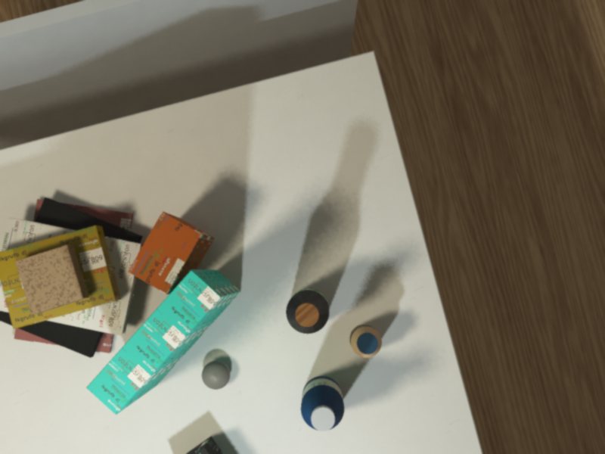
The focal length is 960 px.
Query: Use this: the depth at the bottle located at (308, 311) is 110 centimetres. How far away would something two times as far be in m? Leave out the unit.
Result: 2.2
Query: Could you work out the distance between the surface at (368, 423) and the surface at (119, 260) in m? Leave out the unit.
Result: 0.4
